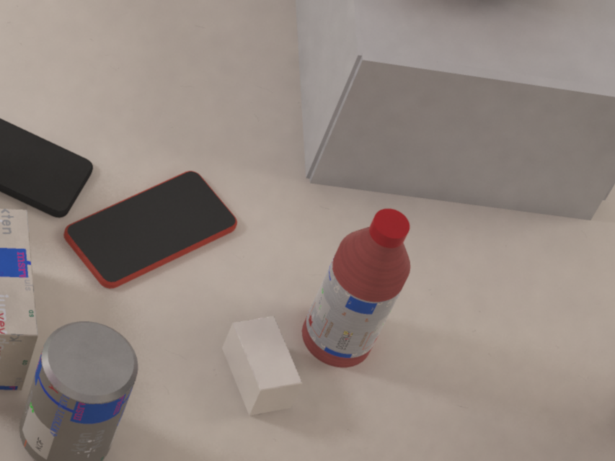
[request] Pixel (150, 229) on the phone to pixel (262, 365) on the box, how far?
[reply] 0.17 m
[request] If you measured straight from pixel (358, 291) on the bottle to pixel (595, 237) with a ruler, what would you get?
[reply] 0.33 m
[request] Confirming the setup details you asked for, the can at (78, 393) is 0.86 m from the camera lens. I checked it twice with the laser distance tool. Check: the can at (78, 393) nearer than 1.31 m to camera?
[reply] yes
